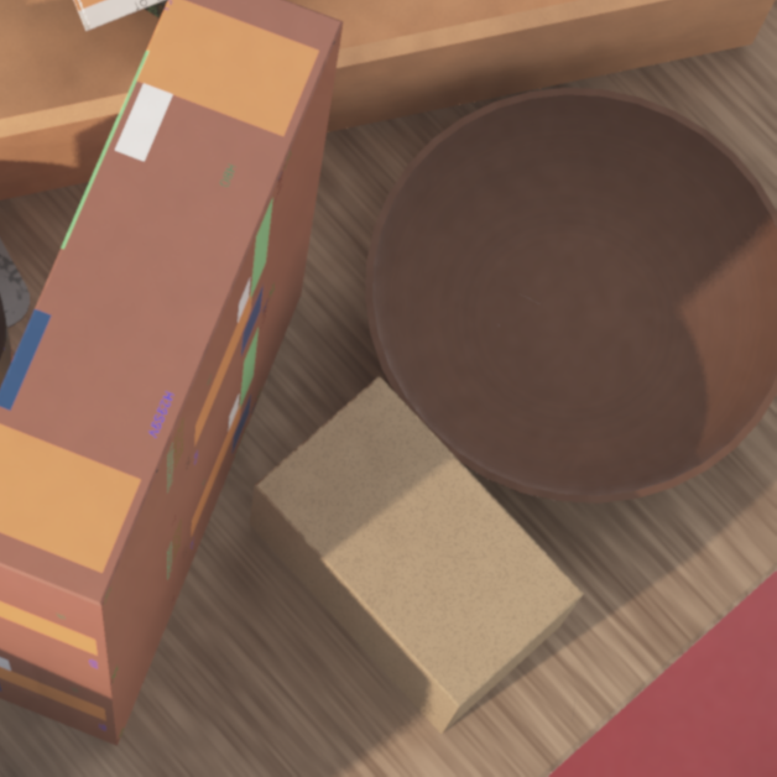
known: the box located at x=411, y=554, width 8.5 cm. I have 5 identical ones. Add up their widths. 42.5 cm
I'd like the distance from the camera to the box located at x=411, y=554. approximately 82.3 cm
